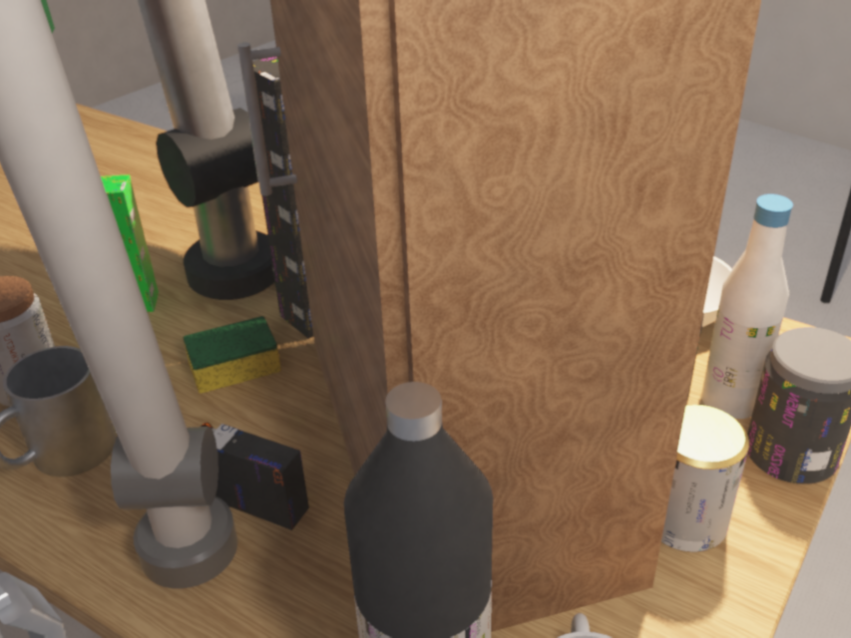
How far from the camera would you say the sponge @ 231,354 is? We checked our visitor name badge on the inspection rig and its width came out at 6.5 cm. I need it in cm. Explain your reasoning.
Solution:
Real span: about 9.2 cm
Opposite edges: (189, 365), (276, 341)
Span in the image = sqrt((276 - 189)^2 + (365 - 341)^2) = 90 px
Focal length: about 930 px
Distance = focal length * real span / span in the image = 930 * 9.2 / 90 = 95.1 cm
